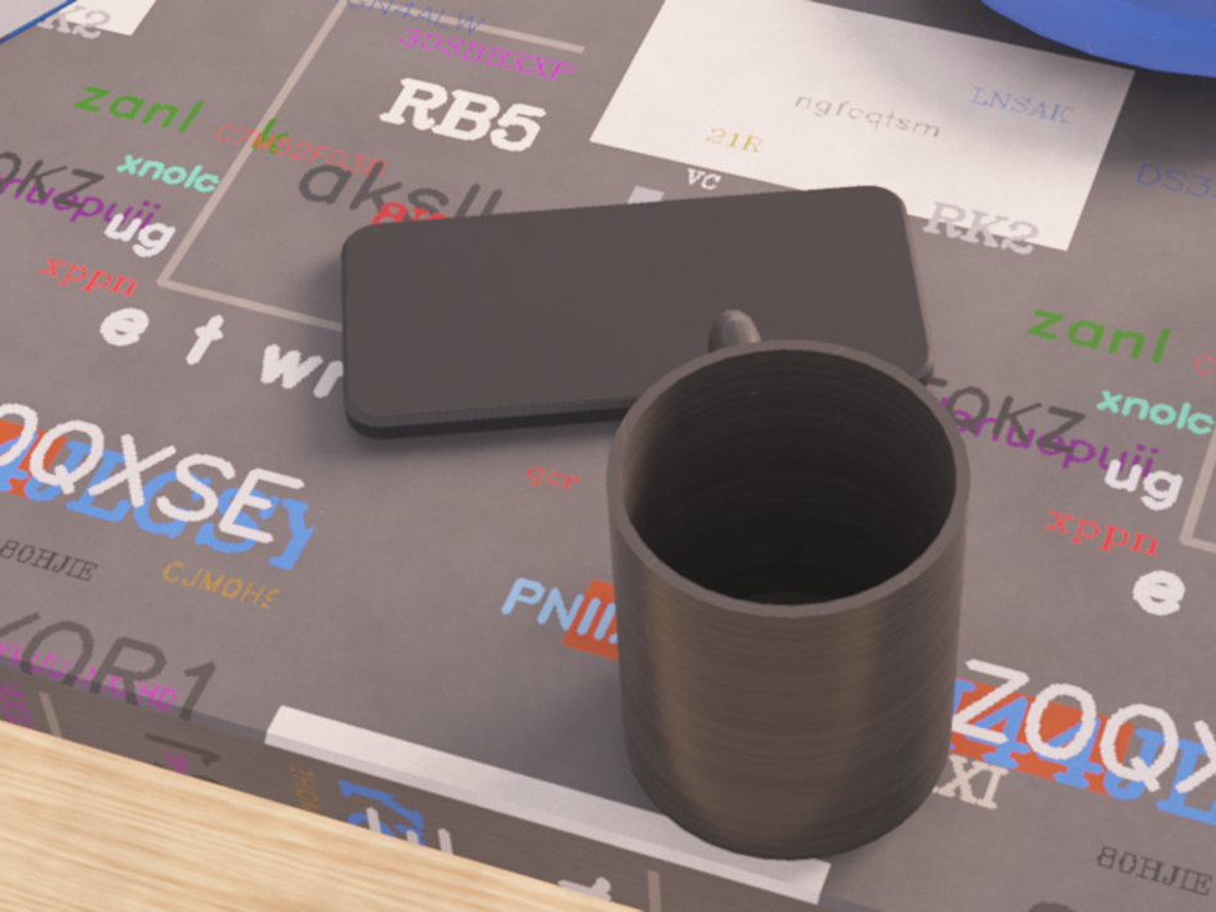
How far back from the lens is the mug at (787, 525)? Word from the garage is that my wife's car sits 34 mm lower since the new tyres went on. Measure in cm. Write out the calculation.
Actual span ~ 7.7 cm
Endpoints: (613, 575), (961, 600)
Apparent span = sqrt((961 - 613)**2 + (600 - 575)**2) = 349 px
Focal length ~ 2970 px
Depth = focal length * actual span / apparent span = 2970 * 7.7 / 349 = 65.5 cm
